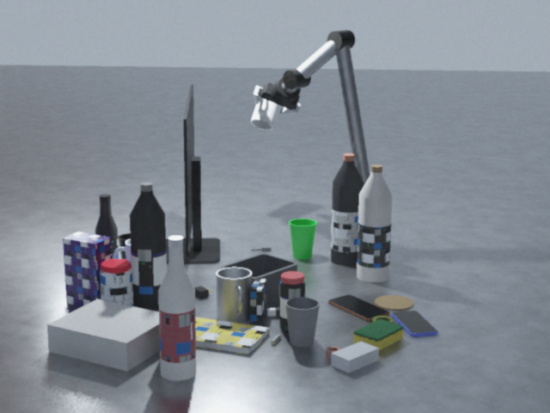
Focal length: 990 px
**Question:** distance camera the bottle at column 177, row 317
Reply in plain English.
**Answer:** The depth is 2.04m.

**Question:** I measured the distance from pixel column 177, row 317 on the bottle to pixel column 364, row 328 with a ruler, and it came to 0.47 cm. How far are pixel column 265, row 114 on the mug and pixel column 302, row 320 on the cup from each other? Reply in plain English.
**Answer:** They're about 1.03m apart.

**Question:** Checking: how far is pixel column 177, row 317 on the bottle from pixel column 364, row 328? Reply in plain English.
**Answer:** It looks closer to 0.47m, so I'd double-check that 0.47 cm.

